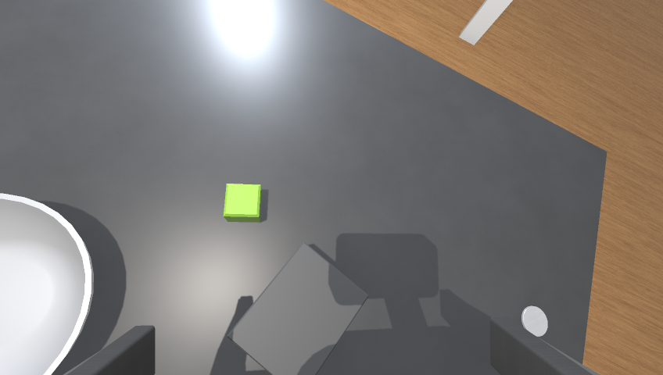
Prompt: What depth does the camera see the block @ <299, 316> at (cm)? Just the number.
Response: 16.4

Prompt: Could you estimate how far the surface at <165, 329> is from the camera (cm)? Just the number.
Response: 18.4

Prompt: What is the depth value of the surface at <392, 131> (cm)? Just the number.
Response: 25.8

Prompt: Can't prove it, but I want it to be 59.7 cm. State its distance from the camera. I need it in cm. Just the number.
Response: 25.8

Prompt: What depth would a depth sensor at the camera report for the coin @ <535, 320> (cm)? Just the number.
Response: 23

